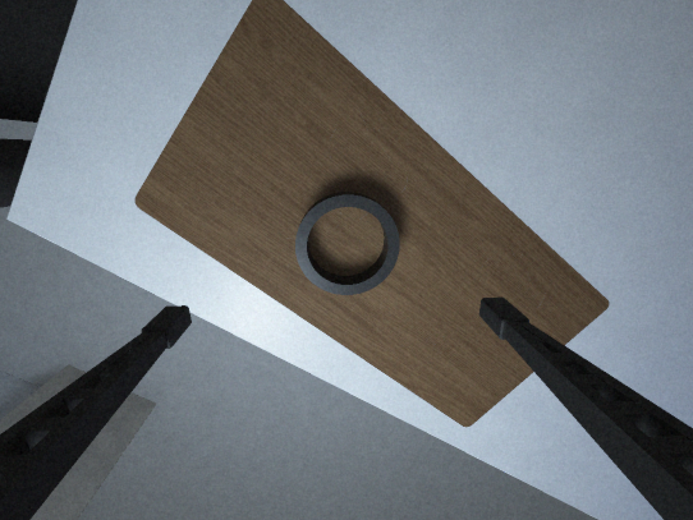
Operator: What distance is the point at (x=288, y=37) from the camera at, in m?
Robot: roughly 0.26 meters
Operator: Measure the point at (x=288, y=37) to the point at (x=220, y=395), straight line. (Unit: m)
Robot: roughly 1.56 meters
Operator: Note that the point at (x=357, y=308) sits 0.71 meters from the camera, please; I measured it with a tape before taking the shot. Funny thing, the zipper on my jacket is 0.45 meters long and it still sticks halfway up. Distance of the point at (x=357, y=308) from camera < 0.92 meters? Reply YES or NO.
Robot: YES
